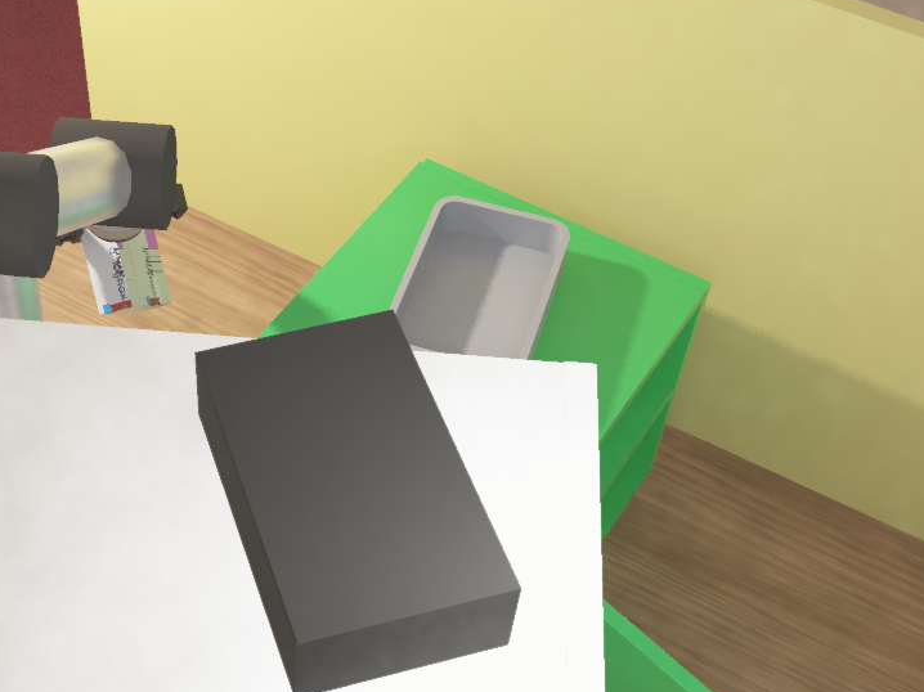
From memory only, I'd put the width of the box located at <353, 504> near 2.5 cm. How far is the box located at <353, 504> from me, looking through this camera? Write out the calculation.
Actual size ≈ 9.8 cm
Endpoints: (239, 536), (462, 461)
Size in pixels = √((462 - 239)² + (536 - 461)²) = 235 px
Focal length ≈ 1540 px
Distance = focal length × actual size / size in pixels = 1540 × 9.8 / 235 = 64.2 cm
